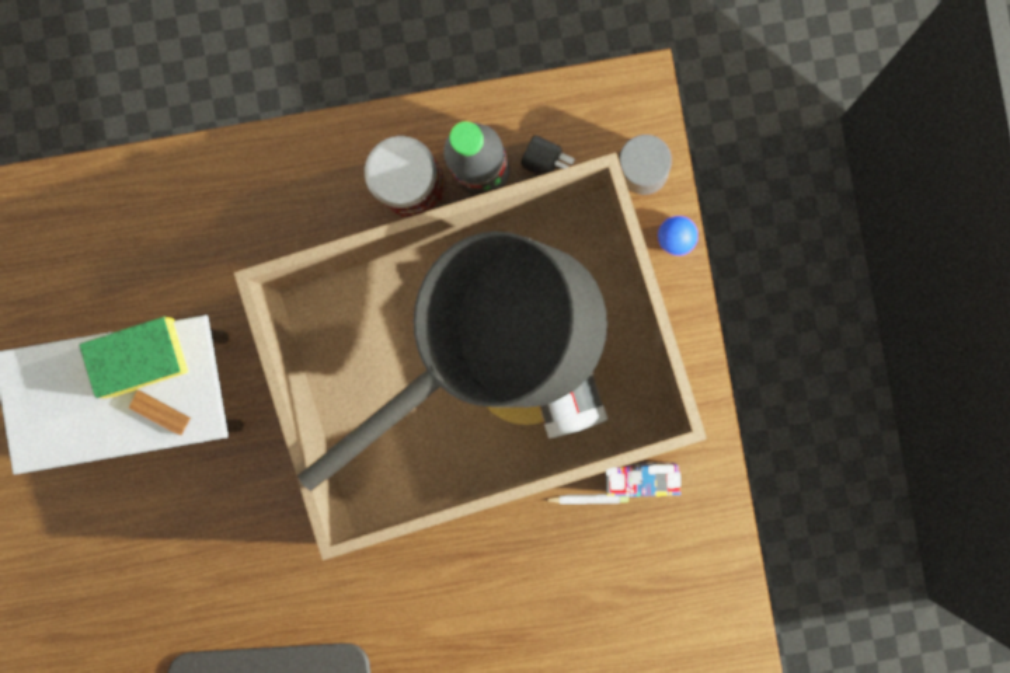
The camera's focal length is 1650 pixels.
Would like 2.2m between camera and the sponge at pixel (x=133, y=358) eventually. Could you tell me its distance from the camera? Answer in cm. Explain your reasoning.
Actual size ~ 9.5 cm
Opposite edges: (88, 372), (180, 343)
Apparent size = sqrt((180 - 88)**2 + (372 - 343)**2) = 96 px
Distance from the camera = focal length * actual size / apparent size = 1650 * 9.5 / 96 = 163.3 cm
